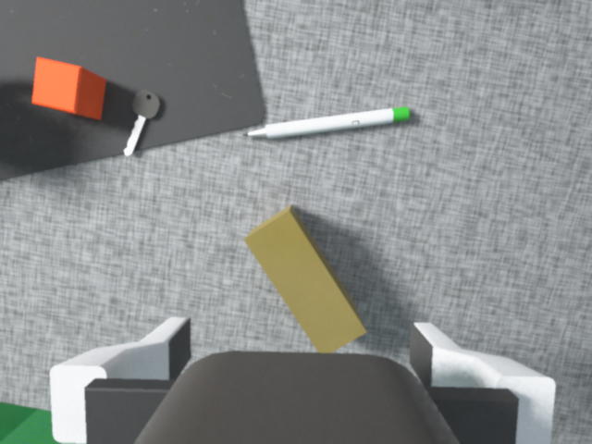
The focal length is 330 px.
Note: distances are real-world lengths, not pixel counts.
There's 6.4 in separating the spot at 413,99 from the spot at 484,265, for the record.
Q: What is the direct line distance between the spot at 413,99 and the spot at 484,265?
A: 6.4 in.
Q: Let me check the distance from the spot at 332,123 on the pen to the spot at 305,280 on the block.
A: About 5.2 in.
